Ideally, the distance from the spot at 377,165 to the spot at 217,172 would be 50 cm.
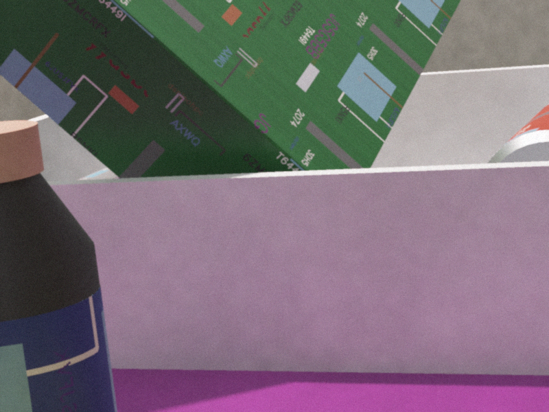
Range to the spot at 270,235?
50.7 cm
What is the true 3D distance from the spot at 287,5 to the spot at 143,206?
11.3 cm
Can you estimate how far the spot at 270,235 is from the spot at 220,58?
7.2 cm
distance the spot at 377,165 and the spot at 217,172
27.7 cm
